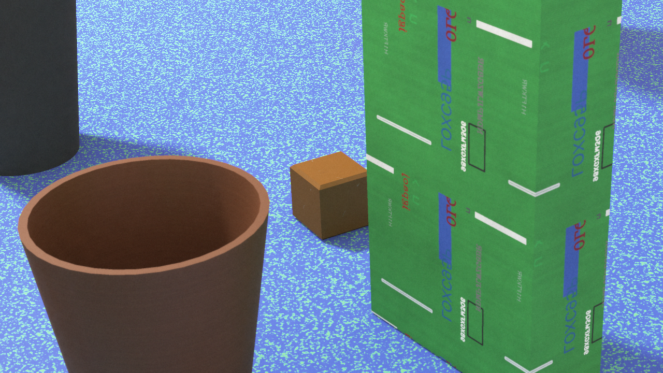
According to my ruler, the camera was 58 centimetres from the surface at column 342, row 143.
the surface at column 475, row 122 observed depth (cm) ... 38.2
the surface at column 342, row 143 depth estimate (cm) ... 58
